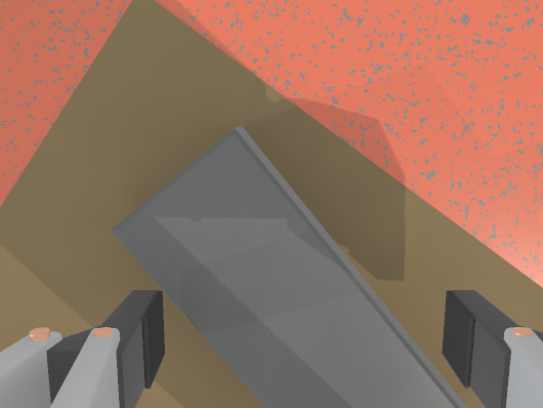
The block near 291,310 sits 6.7 inches from the camera.
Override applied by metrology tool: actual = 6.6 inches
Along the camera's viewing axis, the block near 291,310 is 6.6 inches out.
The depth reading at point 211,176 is 6.3 inches.
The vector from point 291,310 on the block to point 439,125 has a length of 3.2 inches.
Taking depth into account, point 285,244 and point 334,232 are 1.2 inches apart.
